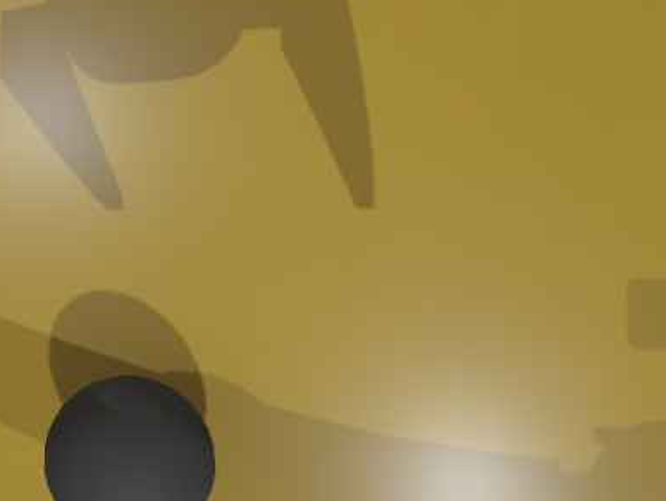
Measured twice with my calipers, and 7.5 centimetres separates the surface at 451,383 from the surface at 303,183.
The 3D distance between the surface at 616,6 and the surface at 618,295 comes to 9.3 centimetres.
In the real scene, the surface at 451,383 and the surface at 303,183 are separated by 7.5 centimetres, point to point.
